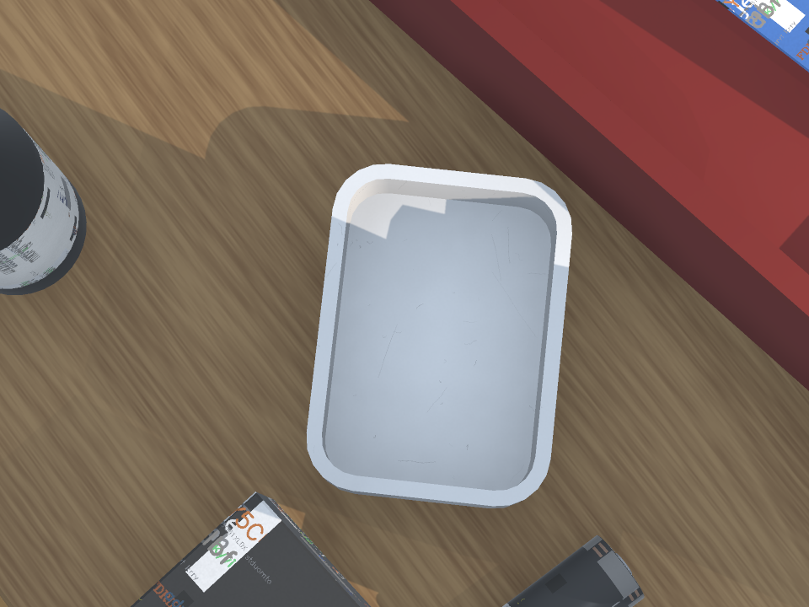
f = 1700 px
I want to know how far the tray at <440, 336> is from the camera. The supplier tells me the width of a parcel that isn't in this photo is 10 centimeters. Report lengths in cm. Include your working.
Real span ≈ 8.2 cm
Opposite edges: (319, 323), (561, 349)
Apparent span = √((561 - 319)² + (349 - 323)²) = 243 px
Depth = focal length × real span / apparent span = 1700 × 8.2 / 243 = 57.4 cm
